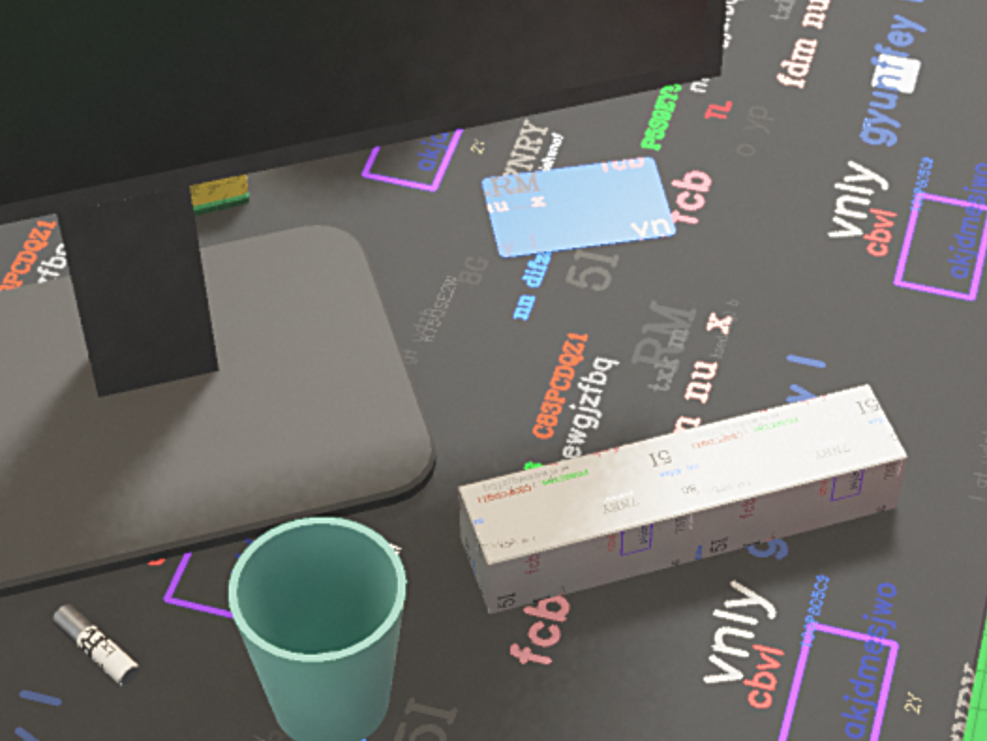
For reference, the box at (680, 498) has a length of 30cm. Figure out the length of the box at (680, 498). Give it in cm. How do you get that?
Physical span ≈ 30.0 cm (as stated)
So the length is 30.0 cm.
